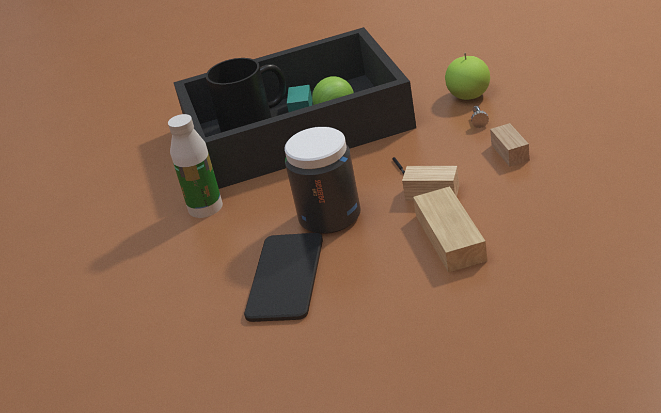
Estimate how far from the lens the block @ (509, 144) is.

~127 cm.

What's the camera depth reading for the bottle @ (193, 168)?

~125.6 cm.

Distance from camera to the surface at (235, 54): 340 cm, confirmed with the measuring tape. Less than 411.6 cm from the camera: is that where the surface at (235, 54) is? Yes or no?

Yes.

